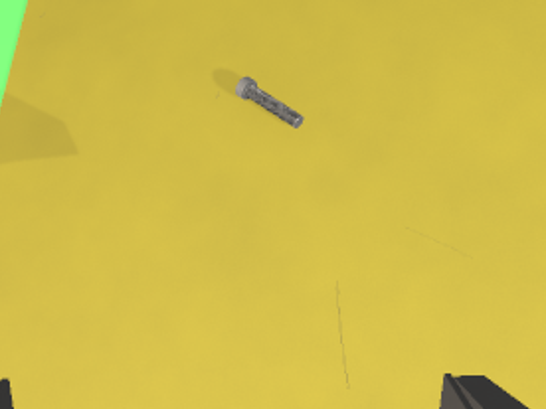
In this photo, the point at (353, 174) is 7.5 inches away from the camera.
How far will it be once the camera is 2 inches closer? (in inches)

5.5 inches

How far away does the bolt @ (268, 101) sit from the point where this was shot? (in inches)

7.9 inches

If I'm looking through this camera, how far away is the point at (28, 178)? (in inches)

8.7 inches

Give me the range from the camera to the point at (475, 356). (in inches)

6.5 inches

